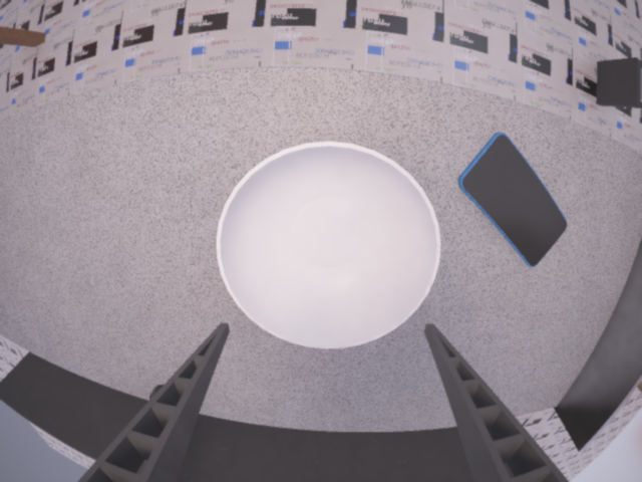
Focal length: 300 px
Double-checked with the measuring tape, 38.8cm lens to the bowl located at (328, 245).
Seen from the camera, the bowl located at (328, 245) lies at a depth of 38.8cm.
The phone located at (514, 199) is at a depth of 34.7cm.
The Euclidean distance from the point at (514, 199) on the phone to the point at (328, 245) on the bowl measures 26.6cm.
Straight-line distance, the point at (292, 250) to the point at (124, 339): 41.1cm.
